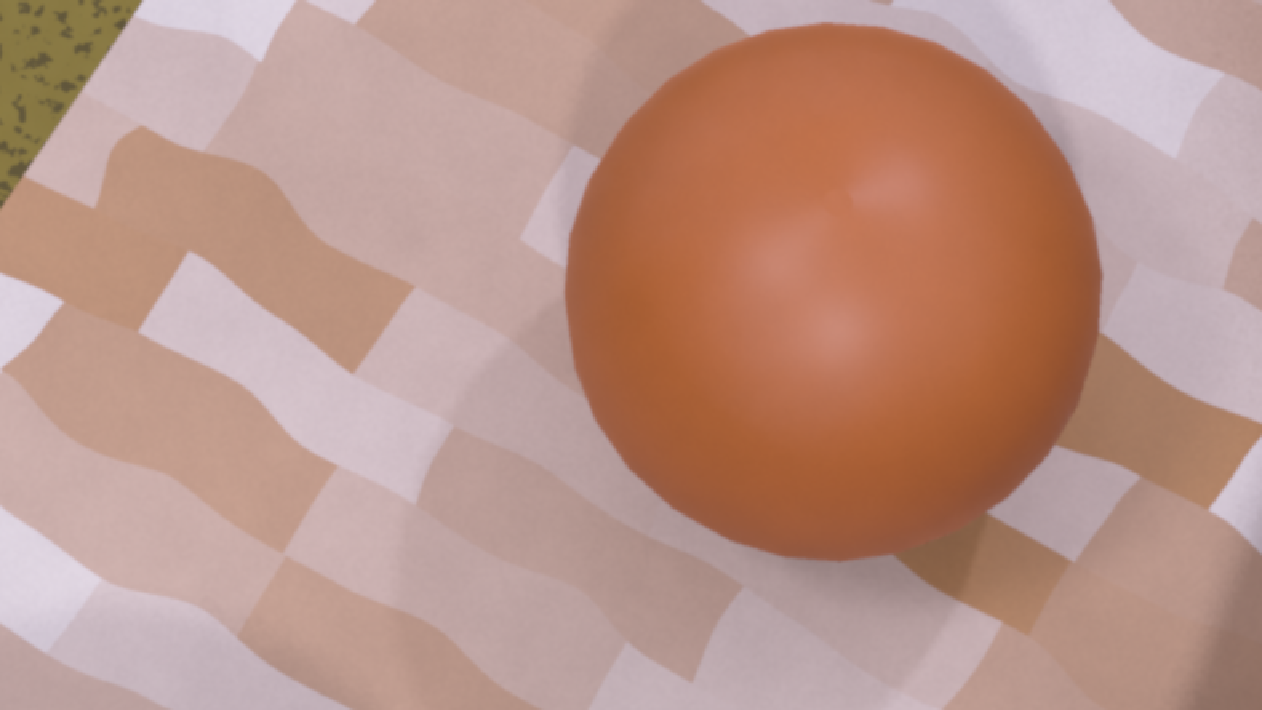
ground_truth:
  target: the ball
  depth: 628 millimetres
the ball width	69 millimetres.
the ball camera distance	628 millimetres.
